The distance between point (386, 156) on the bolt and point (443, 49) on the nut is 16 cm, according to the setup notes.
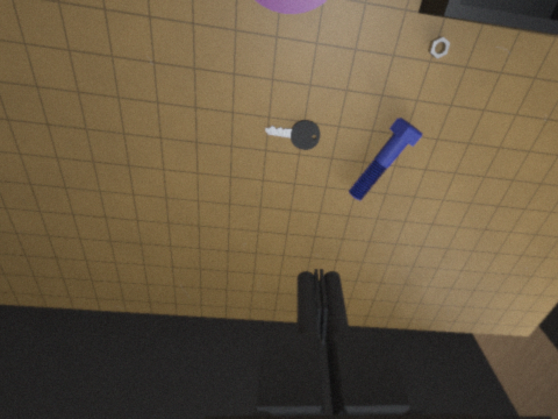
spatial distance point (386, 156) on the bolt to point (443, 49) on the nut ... 16 cm.
